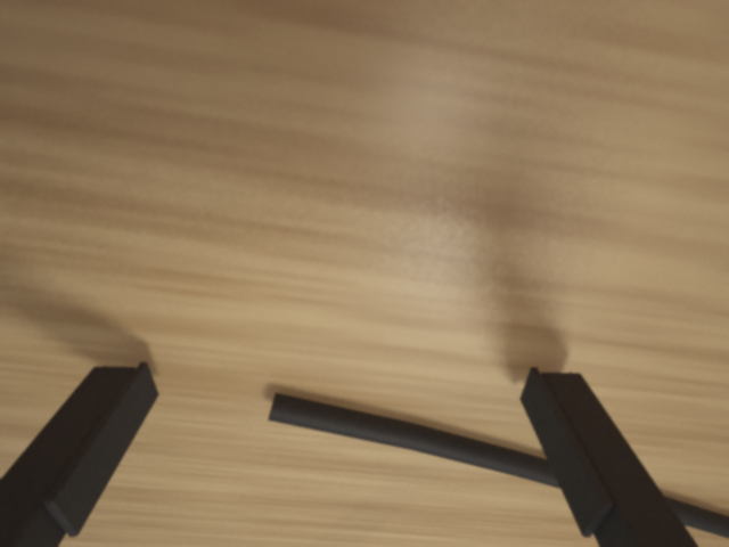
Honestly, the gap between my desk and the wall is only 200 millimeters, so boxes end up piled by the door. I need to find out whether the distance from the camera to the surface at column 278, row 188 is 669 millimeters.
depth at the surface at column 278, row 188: 70 millimeters.
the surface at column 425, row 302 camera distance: 83 millimeters.
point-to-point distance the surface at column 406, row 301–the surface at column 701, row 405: 89 millimeters.
